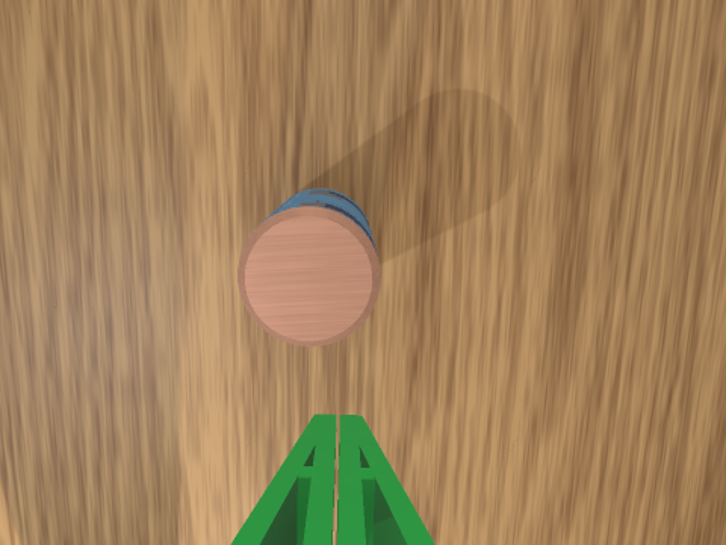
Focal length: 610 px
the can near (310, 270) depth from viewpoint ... 275 millimeters.
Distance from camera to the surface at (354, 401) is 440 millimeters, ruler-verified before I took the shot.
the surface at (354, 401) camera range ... 440 millimeters.
